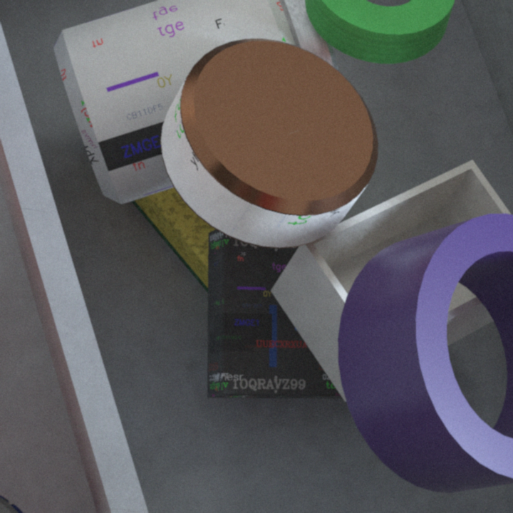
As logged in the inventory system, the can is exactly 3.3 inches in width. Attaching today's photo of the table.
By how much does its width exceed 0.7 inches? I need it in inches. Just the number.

2.6

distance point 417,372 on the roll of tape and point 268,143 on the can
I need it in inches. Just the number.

4.6

